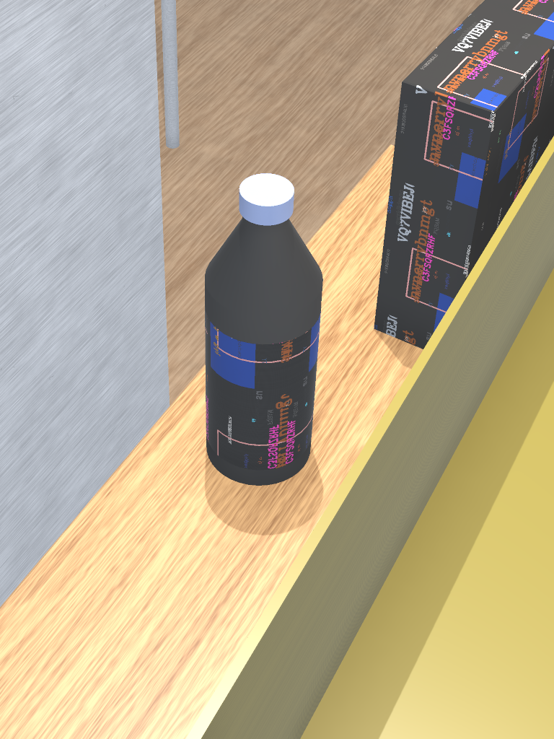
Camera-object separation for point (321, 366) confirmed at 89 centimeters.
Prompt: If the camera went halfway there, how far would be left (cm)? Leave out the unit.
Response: 44.5

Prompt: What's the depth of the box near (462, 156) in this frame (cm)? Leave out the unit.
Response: 78.7

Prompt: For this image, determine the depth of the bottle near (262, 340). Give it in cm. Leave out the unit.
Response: 72.4

